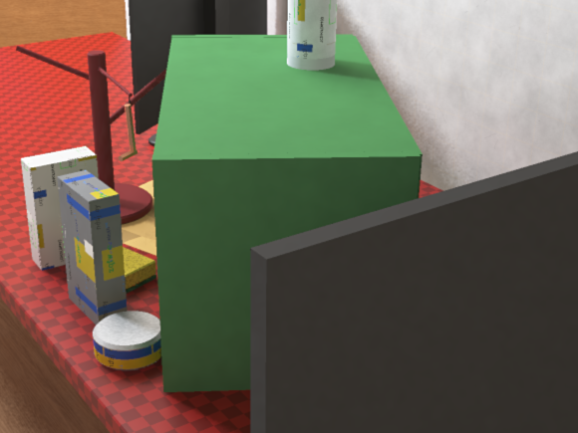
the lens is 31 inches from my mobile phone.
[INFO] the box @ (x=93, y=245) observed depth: 44 inches
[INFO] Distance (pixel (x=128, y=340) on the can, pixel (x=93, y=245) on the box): 5 inches
